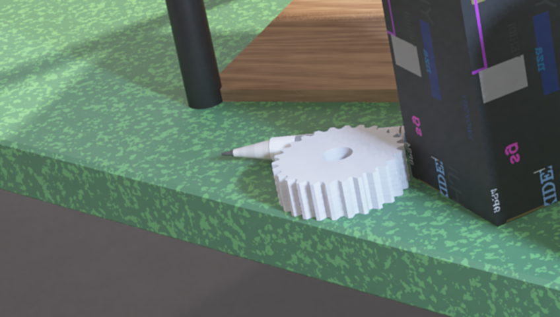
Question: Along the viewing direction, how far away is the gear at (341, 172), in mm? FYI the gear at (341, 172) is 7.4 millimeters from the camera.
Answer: It looks closer to 894 millimeters, so I'd double-check that 7.4 millimeters.

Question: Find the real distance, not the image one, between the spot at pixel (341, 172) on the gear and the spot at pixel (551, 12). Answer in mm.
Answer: 116 millimeters

